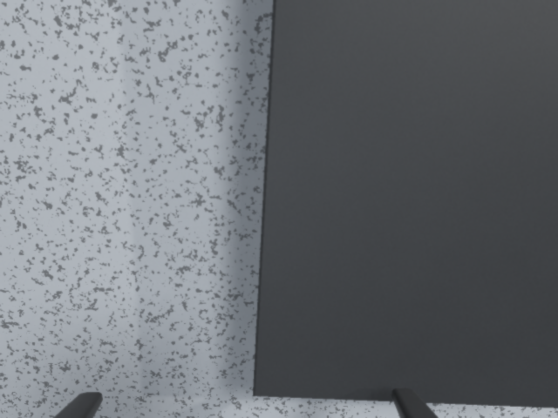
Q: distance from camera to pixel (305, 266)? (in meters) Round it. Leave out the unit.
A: 0.1
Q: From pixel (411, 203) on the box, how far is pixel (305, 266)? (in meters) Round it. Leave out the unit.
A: 0.03
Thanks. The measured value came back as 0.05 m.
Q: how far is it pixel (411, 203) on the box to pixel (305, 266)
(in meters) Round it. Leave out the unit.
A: 0.05
